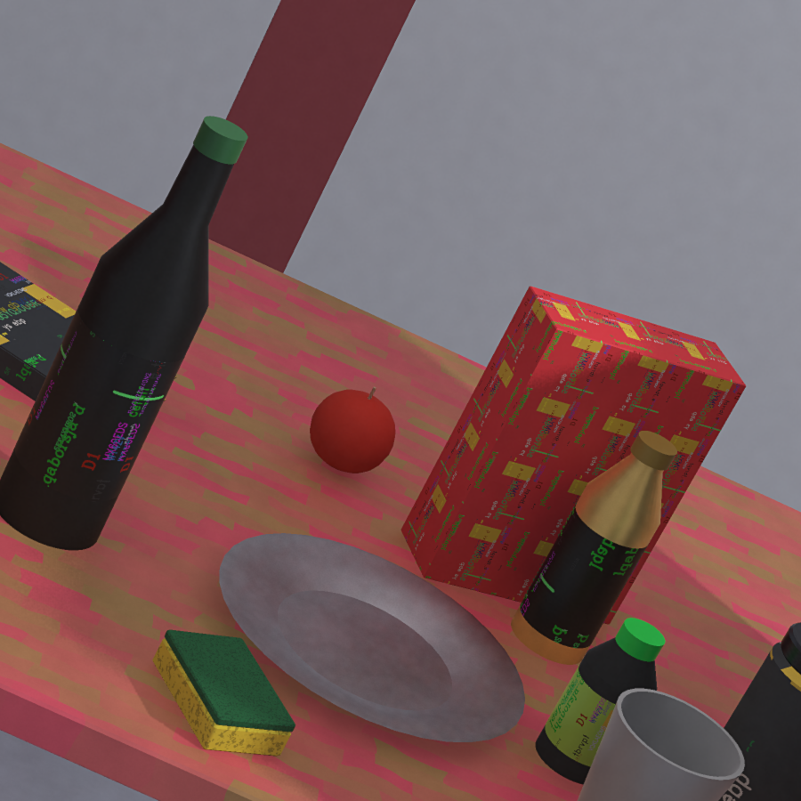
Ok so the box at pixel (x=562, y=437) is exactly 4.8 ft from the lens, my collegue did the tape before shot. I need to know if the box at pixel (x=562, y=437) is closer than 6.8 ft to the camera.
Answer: Yes
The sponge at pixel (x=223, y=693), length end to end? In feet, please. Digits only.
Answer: 0.2
